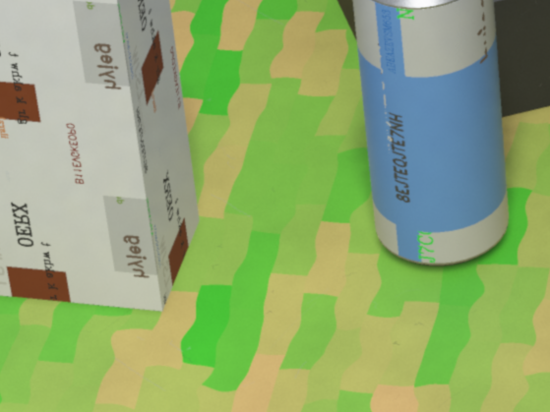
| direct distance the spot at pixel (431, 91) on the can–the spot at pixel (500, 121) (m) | 0.05 |
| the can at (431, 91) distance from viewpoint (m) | 1.45 |
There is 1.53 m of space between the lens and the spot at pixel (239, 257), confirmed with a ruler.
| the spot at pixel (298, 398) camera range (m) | 1.46 |
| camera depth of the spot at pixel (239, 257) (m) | 1.53 |
